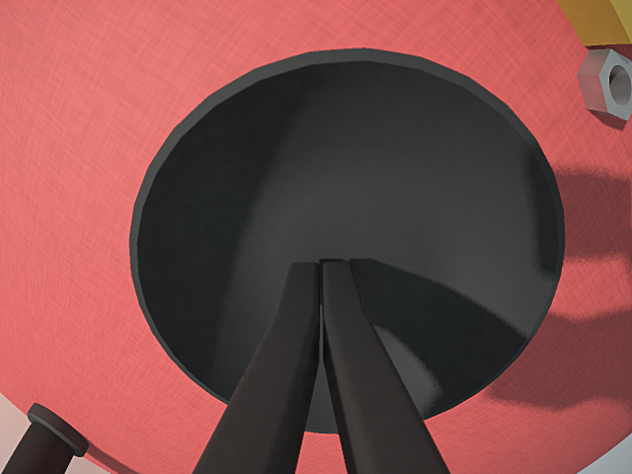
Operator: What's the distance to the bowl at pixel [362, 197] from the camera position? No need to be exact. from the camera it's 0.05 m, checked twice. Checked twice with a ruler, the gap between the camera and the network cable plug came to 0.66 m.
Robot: 0.05 m
